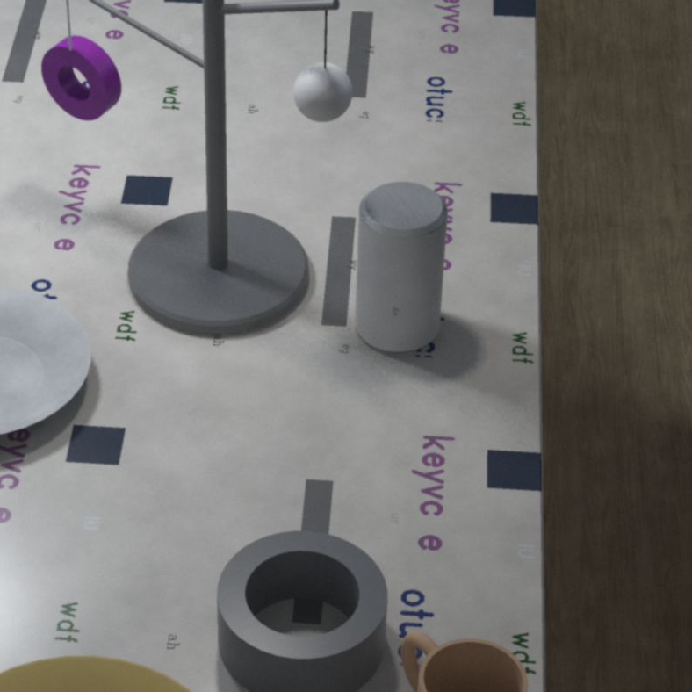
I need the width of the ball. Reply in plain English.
The ball measures 0.04 meters across.

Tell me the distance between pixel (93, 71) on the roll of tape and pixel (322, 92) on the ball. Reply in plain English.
Straight-line distance, pixel (93, 71) on the roll of tape to pixel (322, 92) on the ball: 0.23 meters.

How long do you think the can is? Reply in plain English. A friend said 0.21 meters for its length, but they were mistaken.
Along its longest axis, the can measures 0.13 meters.

